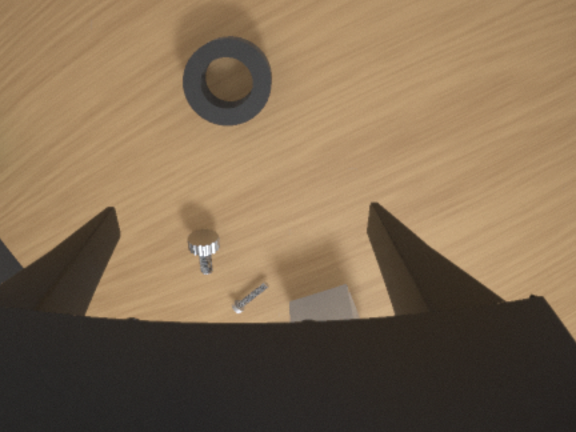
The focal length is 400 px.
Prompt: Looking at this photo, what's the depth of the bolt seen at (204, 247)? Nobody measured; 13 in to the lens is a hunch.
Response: approx. 11.1 in

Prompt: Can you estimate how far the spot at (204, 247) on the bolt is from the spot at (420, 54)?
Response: approx. 7.9 in

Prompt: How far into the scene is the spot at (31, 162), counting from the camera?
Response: approx. 10.6 in

